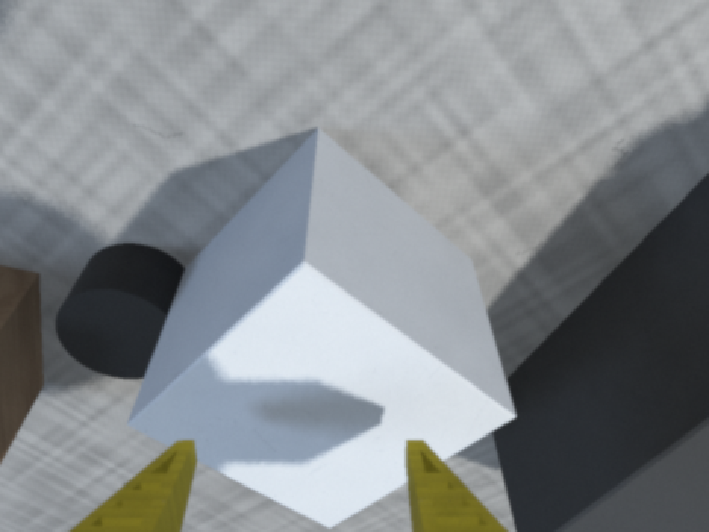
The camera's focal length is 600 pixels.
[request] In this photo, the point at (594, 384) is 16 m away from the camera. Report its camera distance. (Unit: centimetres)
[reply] It looks closer to 15.8 centimetres, so I'd double-check that 16 m.
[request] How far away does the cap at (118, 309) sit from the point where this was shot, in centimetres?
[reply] About 15 centimetres.
